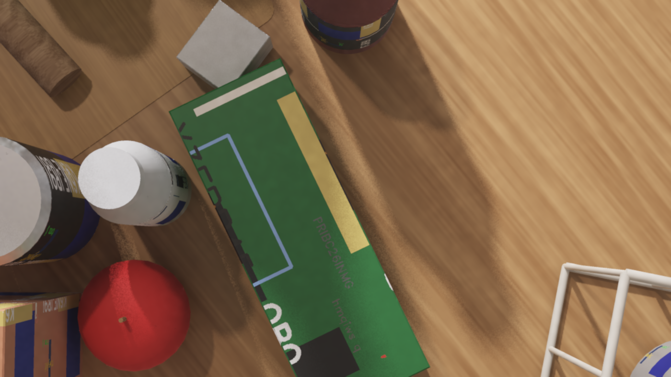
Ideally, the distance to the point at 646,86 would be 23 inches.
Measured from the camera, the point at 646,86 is 25.8 inches away.
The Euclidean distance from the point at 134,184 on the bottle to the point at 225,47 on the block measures 5.3 inches.
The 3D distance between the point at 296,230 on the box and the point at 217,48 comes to 4.8 inches.
